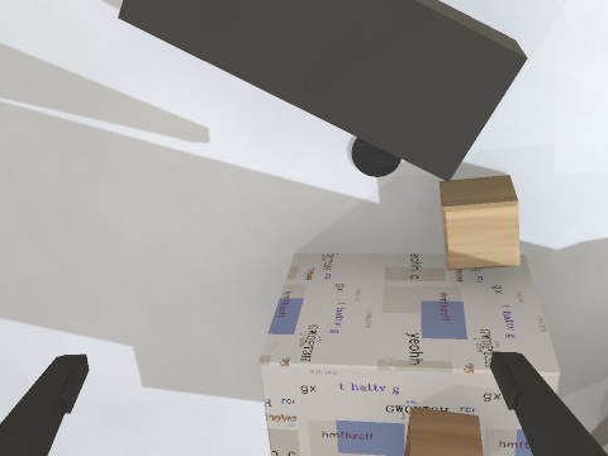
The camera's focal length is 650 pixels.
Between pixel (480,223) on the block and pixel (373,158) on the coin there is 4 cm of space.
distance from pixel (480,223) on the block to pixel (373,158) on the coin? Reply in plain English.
No need to estimate: it's 4 cm.
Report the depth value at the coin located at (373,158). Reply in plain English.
The camera is 21 cm from the coin located at (373,158).
